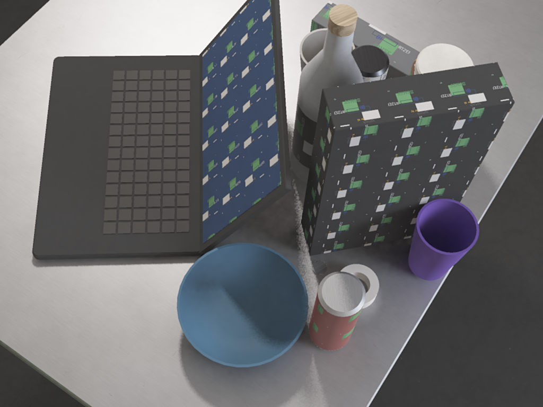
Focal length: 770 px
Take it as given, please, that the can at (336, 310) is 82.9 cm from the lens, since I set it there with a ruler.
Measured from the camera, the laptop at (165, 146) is 106 cm away.
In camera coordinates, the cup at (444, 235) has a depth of 98.6 cm.
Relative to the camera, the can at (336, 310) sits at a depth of 82.9 cm.
